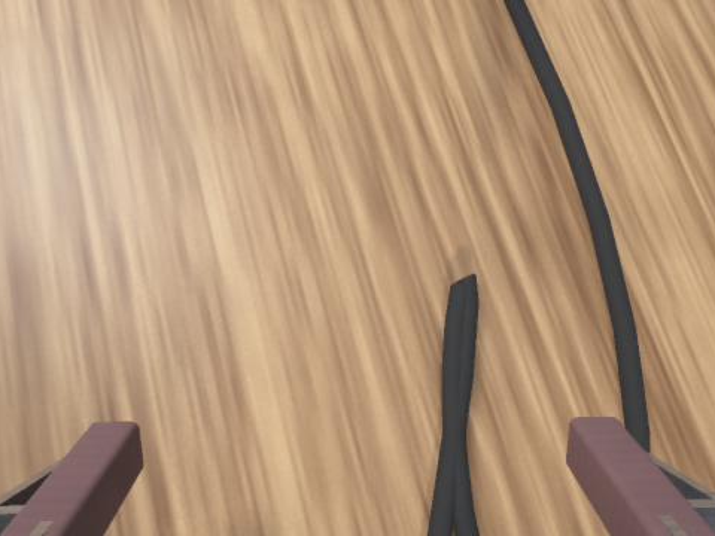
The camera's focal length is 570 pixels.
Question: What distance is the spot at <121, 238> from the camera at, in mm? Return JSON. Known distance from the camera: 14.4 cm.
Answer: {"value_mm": 144}

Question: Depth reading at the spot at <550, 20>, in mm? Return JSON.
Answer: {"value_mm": 178}

